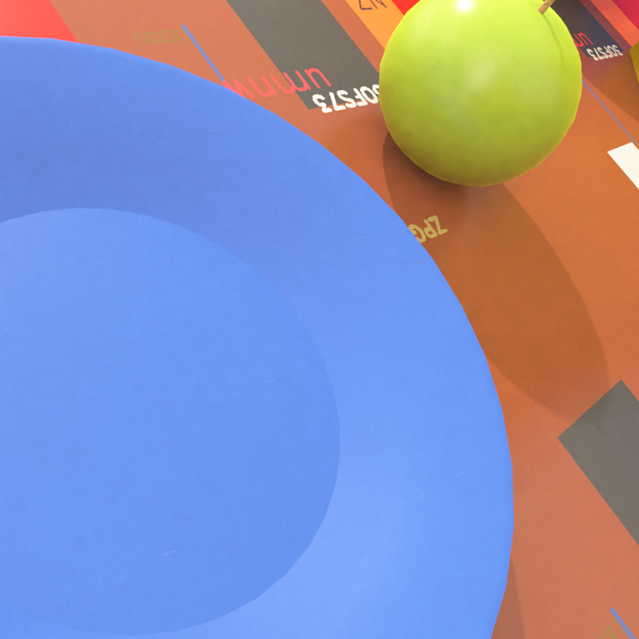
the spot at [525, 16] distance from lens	242mm
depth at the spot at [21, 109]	188mm
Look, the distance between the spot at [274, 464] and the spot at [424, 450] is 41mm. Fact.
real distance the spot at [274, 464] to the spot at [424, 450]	41mm
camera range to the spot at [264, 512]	174mm
